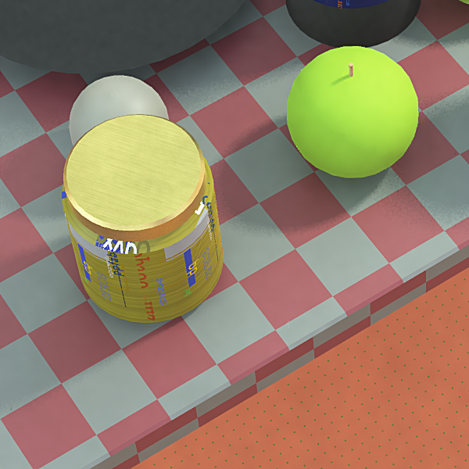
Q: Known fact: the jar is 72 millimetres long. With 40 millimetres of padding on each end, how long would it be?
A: 152 millimetres
